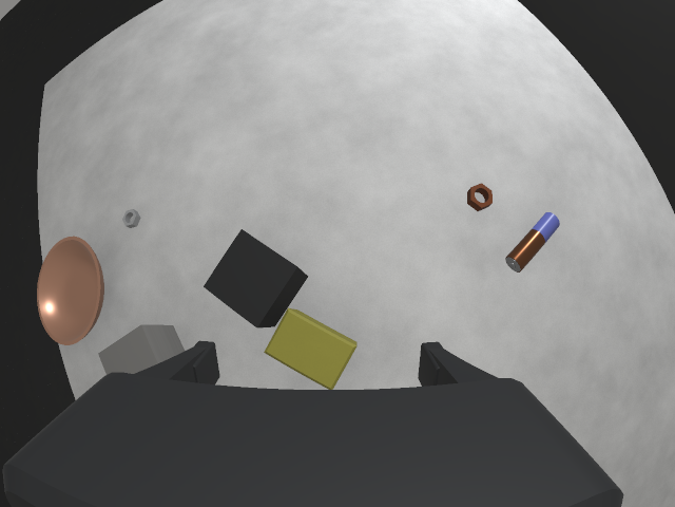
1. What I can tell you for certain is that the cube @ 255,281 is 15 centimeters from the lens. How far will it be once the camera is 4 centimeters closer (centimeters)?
11 centimeters
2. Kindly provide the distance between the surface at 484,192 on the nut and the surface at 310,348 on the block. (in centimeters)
13.4 centimeters
